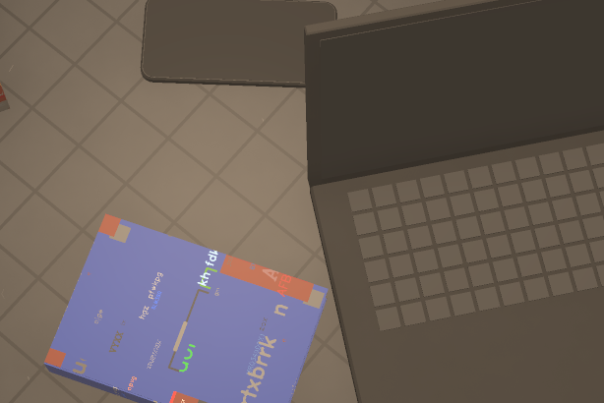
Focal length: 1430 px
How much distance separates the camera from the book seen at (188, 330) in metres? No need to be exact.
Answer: 1.04 m
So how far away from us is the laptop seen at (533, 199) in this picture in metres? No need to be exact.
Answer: 1.09 m
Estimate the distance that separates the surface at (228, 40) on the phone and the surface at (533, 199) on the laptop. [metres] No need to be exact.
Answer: 0.27 m
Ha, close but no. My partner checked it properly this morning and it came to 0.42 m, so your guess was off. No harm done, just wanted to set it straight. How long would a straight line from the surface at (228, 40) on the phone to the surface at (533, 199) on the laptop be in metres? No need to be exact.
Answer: 0.42 m
